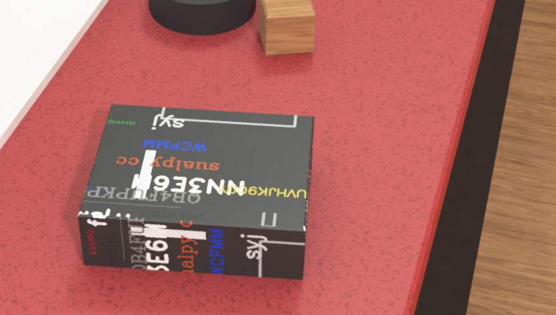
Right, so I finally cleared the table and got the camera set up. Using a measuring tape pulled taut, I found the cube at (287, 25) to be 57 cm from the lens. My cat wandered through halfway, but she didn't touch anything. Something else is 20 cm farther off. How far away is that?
77 cm
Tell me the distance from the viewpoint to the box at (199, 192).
About 46 cm
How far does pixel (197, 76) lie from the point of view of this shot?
About 57 cm
